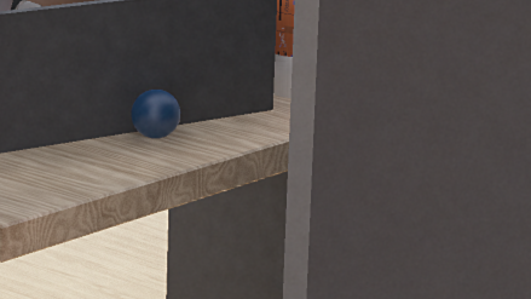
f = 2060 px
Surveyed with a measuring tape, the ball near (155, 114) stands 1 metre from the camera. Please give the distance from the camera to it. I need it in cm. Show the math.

Distance = 100.0 cm (as stated)
Answer: 100.0 cm
